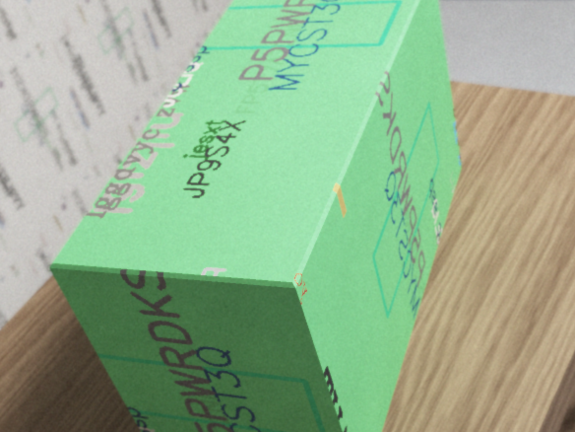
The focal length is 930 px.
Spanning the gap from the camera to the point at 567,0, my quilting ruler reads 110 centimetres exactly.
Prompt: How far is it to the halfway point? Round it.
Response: 55 centimetres.

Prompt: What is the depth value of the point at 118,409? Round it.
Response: About 20 centimetres.

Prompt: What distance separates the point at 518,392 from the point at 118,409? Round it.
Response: About 9 centimetres.

